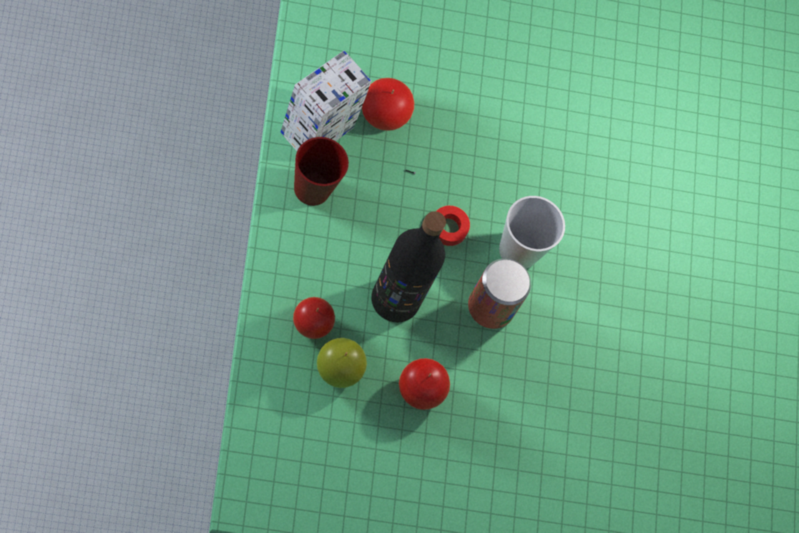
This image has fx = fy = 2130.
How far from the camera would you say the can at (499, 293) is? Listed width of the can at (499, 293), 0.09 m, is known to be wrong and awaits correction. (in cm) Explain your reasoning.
Physical size ≈ 7.2 cm
Opposite edges: (478, 280), (519, 306)
Apparent size = √((519 - 478)² + (306 - 280)²) = 49 px
Depth = focal length · physical size / apparent size = 2130 · 7.2 / 49 = 313.0 cm
